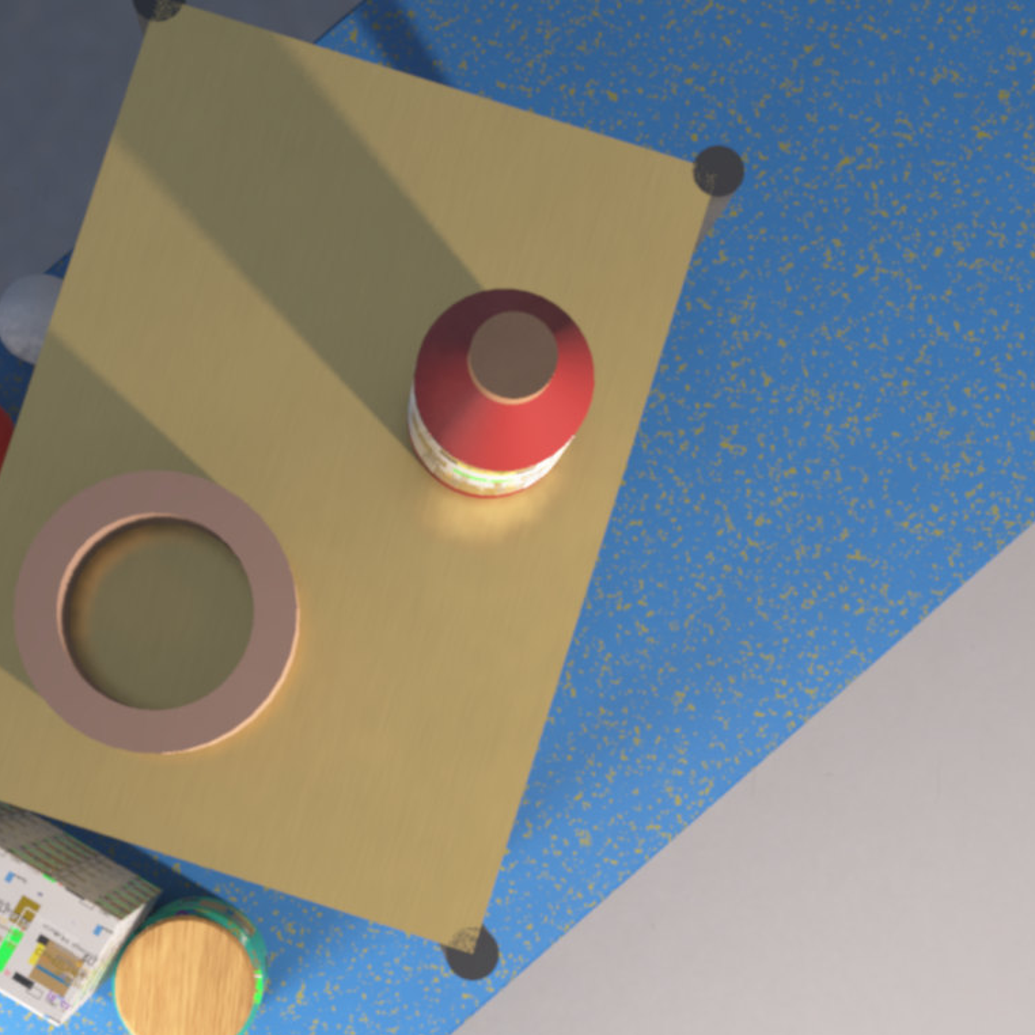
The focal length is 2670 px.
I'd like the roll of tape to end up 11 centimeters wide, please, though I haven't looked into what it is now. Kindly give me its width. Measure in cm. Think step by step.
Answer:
Depth ≈ 102.5 cm
Opposite edges: (22, 657), (289, 568)
Span in the image = √((289 - 22)² + (657 - 568)²) = 281 px
Physical span = depth · span in the image / focal length = 102.5 · 281 / 2670 = 10.8 cm
